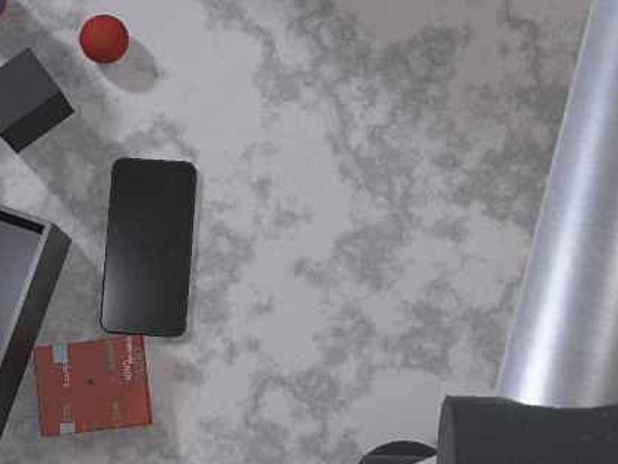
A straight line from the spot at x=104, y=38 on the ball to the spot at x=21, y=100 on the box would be 0.101 meters long.
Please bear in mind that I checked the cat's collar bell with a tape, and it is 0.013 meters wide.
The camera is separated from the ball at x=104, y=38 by 1.334 meters.
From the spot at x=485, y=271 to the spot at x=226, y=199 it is 0.233 meters.
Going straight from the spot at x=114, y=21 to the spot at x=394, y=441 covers 0.431 meters.
